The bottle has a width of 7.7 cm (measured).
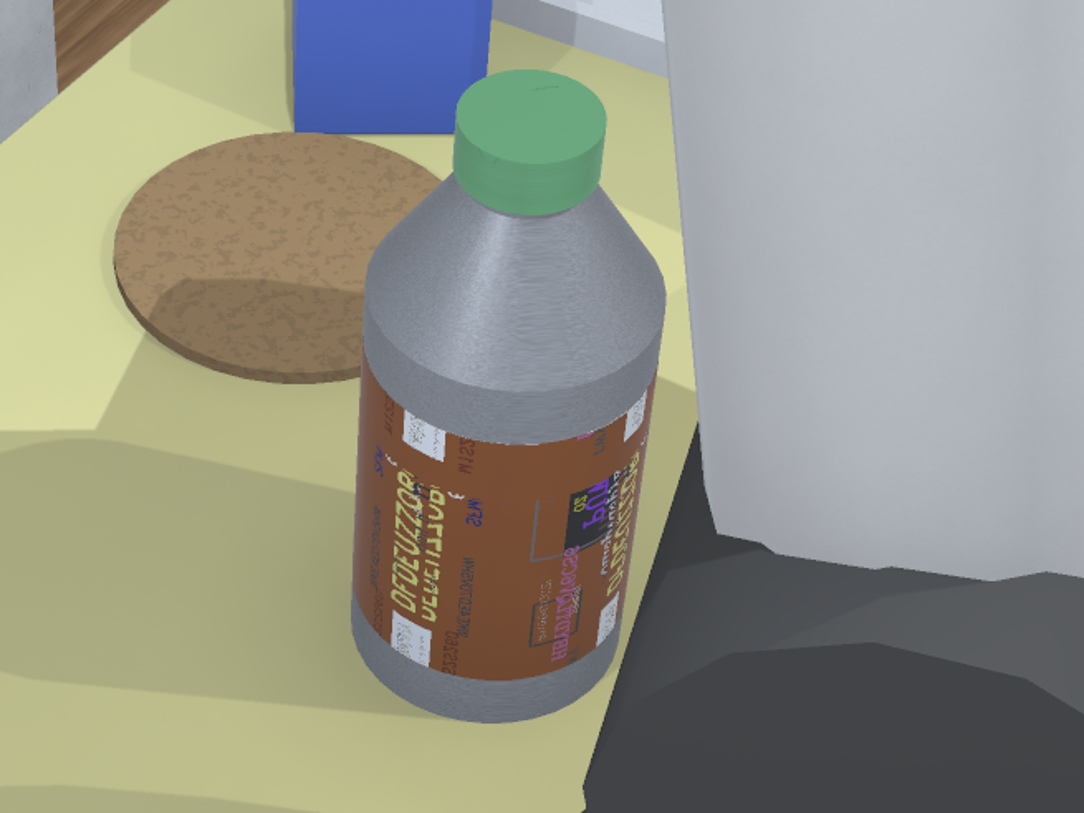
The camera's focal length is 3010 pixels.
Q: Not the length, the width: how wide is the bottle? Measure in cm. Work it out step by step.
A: True size ≈ 7.7 cm (from the question)
There's nothing to calculate: the width is 7.7 cm.
